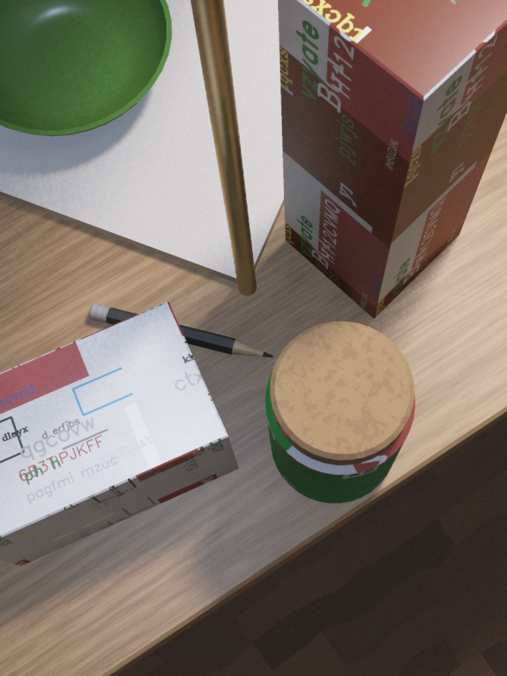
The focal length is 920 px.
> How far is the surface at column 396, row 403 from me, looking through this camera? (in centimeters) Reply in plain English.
Looks like 36.8 cm.
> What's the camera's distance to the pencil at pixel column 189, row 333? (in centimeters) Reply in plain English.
That's 48.4 cm.
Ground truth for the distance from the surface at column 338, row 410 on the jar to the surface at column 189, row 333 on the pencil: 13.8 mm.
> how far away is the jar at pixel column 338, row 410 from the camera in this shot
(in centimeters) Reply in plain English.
Looks like 36.8 cm.
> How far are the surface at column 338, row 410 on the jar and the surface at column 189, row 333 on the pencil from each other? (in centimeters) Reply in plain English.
I think there's been a mix-up: it looks like 13.8 cm, not 13.8 mm.
